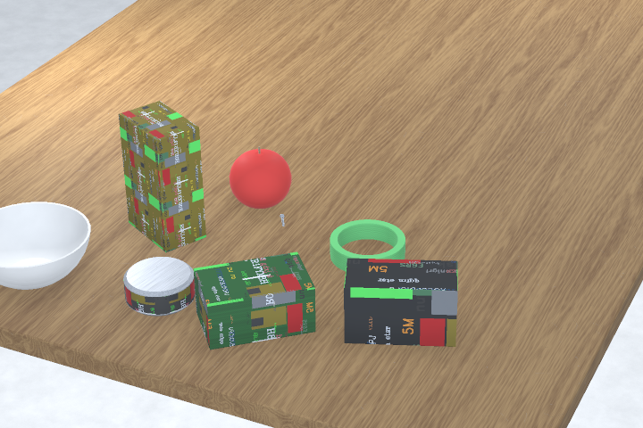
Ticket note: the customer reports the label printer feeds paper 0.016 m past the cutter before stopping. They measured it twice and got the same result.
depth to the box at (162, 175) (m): 1.8
